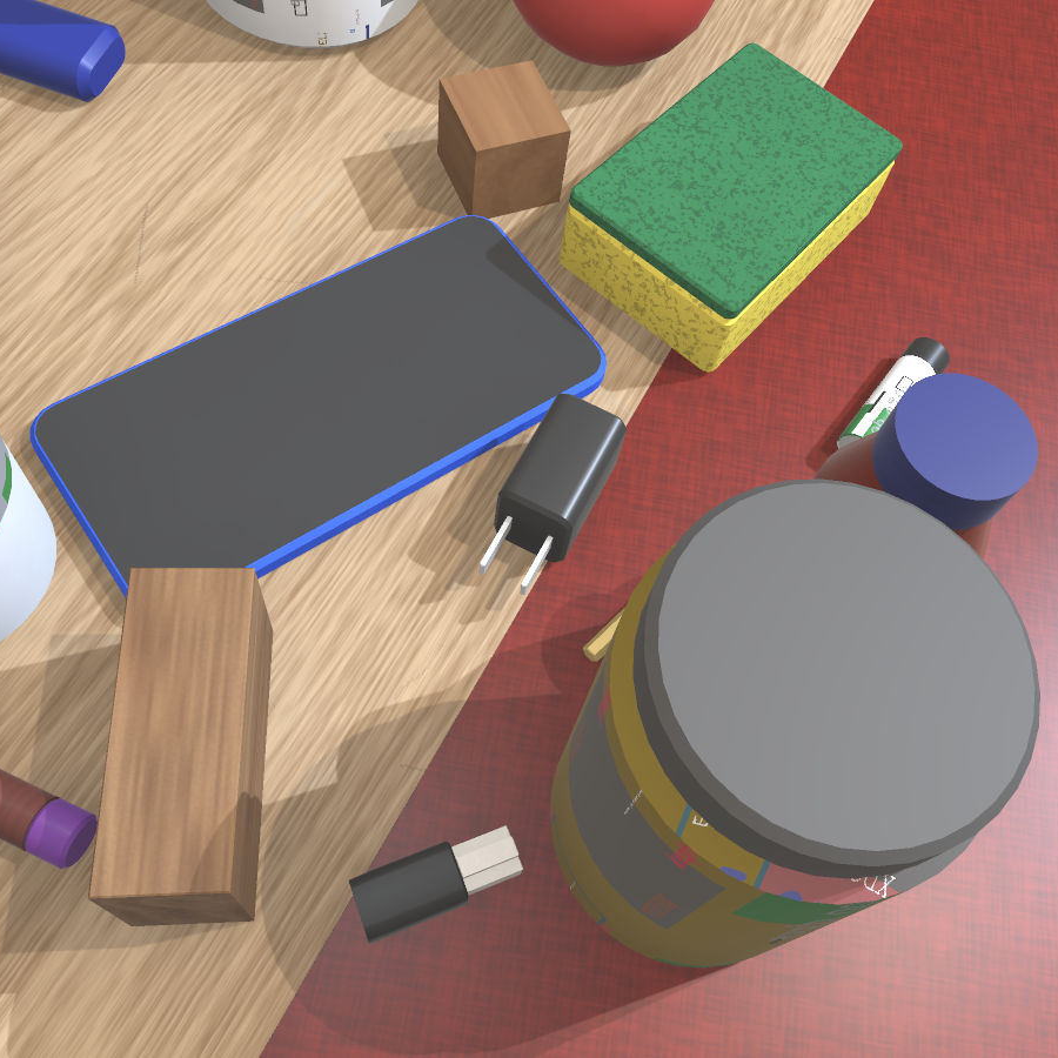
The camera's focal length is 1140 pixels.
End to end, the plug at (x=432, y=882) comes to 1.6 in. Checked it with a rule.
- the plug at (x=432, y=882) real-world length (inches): 1.6
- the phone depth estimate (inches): 13.3
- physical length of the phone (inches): 6.3
